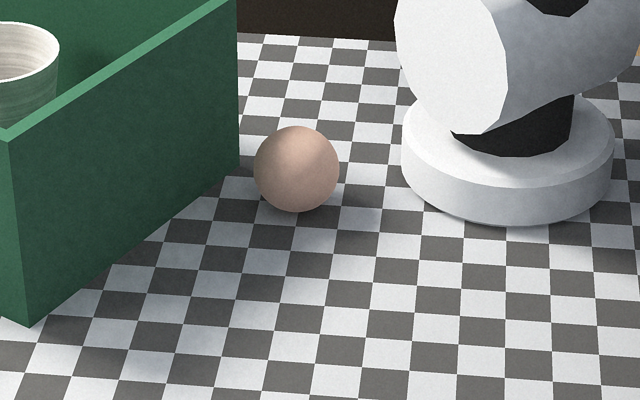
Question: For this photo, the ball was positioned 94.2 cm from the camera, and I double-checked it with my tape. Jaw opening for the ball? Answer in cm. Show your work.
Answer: Depth = 94.2 cm (given)
Opposite edges: (253, 169), (339, 169)
Span in the image = 339 − 253 = 86 px
Focal length ≈ 1580 px
True span = depth × span in the image / focal length = 94.2 × 86 / 1580 = 5.1 cm
